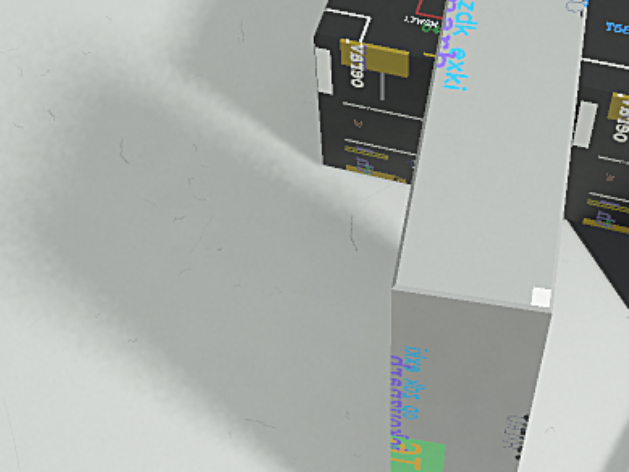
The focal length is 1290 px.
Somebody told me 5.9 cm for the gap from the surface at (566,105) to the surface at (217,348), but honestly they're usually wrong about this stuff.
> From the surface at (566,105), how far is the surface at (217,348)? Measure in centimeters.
19.8 cm
